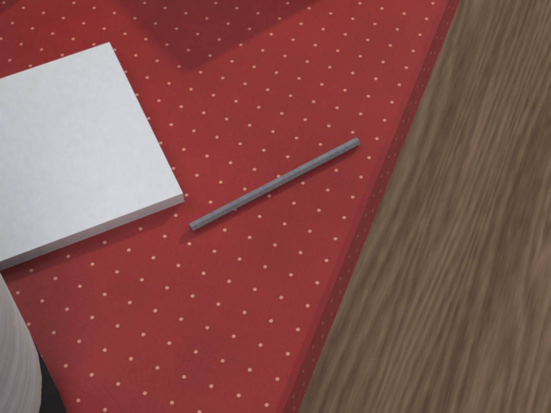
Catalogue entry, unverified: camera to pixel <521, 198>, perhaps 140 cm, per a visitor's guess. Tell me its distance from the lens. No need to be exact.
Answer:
around 126 cm
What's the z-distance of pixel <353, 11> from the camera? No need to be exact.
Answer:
around 42 cm
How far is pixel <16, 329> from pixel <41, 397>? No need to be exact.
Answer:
around 3 cm
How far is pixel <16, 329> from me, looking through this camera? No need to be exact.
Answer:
around 26 cm
